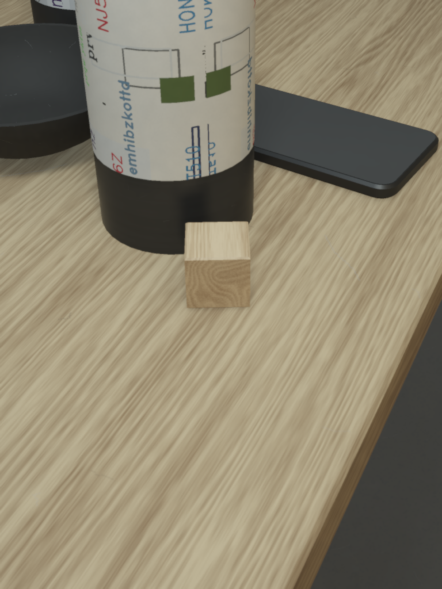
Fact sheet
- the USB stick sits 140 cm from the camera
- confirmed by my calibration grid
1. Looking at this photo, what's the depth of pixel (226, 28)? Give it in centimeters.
roughly 33.9 cm
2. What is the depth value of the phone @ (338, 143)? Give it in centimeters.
roughly 45.9 cm
